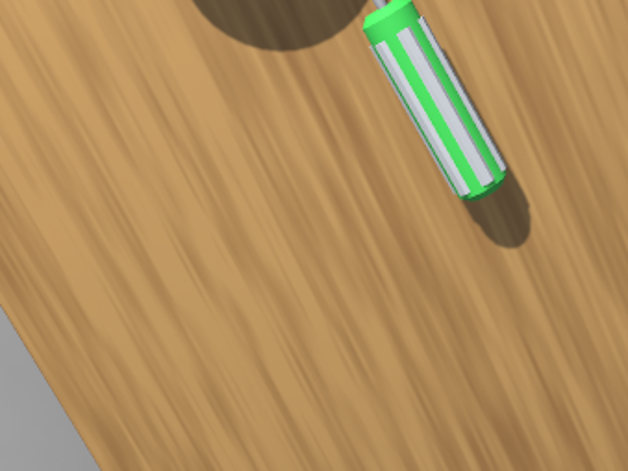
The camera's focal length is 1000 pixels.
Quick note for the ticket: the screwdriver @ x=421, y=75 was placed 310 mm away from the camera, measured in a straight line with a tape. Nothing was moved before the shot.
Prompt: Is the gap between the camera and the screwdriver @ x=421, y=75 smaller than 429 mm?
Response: Yes

